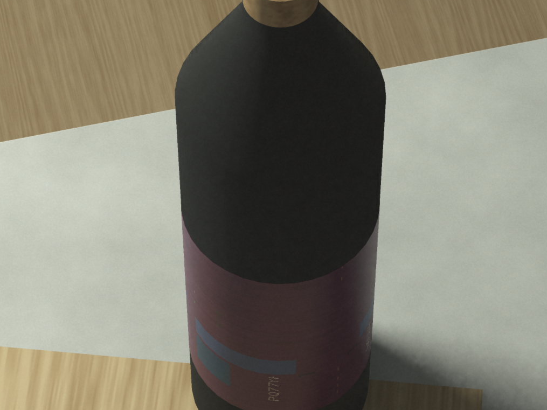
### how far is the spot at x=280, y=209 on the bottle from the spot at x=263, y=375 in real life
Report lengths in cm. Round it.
13 centimetres

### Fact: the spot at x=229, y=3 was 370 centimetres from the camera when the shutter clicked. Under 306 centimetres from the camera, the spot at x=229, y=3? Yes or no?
No

